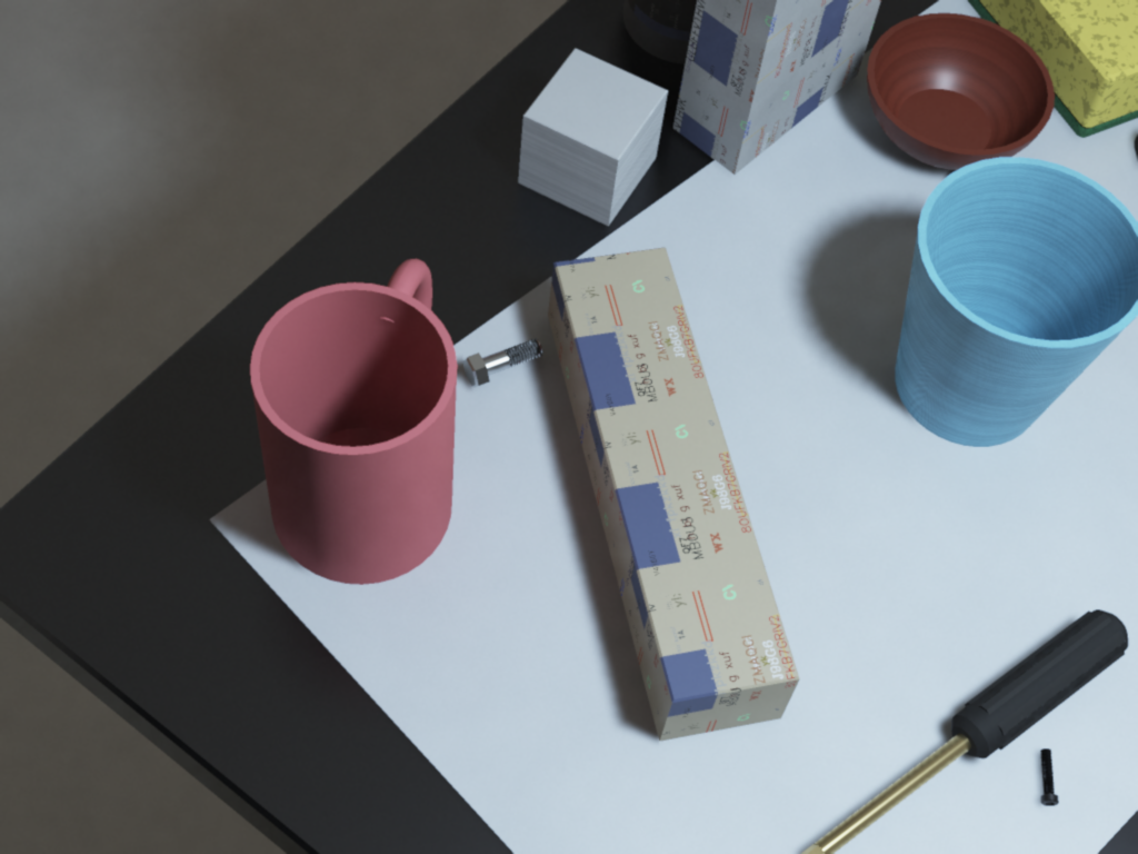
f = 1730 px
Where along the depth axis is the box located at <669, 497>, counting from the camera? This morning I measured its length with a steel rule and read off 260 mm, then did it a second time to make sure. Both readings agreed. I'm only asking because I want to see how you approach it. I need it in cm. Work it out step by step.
Actual size ≈ 26.0 cm (given)
Endpoints: (610, 255), (733, 726)
Size in the image = √((733 - 610)² + (726 - 255)²) = 487 px
Distance from the camera = focal length × actual size / size in the image = 1730 × 26.0 / 487 = 92.4 cm
